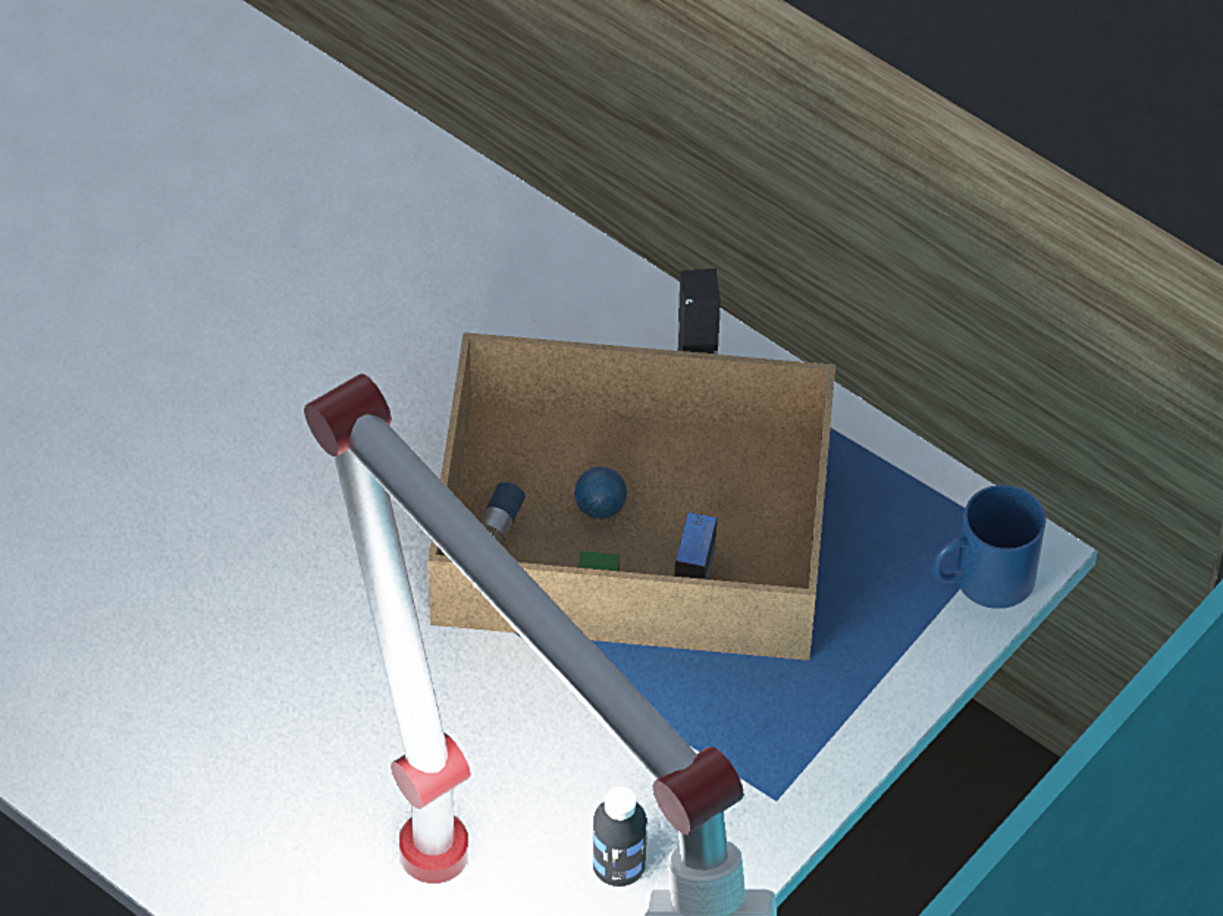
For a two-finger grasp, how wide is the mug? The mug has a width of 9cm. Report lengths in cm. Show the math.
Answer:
Actual span = 9.0 cm (from the question)
No estimate is needed, so the answer is 9.0 cm.
